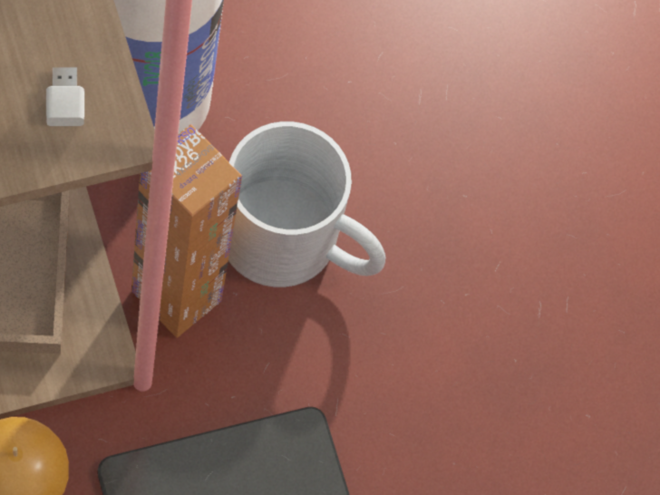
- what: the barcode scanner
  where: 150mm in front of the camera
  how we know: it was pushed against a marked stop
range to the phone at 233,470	1467mm.
